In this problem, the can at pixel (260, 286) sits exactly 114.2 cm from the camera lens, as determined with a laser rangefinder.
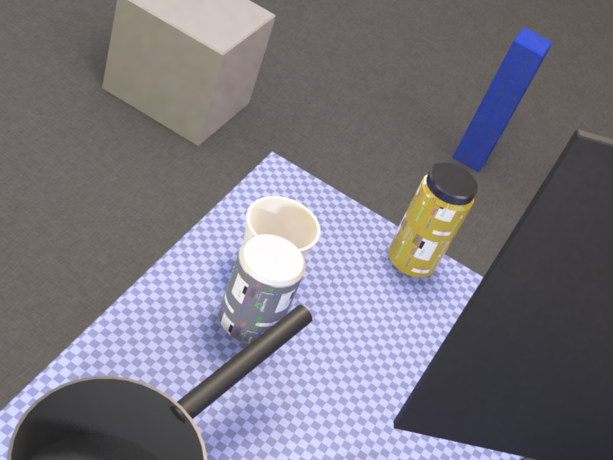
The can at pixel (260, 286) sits 114.2 cm from the camera.
